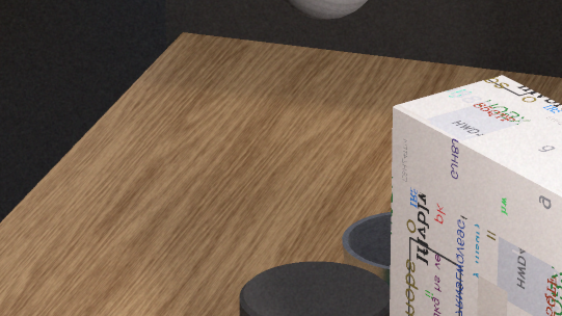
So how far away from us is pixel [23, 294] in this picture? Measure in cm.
170.1 centimeters.
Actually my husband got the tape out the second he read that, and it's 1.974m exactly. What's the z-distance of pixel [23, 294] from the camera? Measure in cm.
197.4 centimeters.
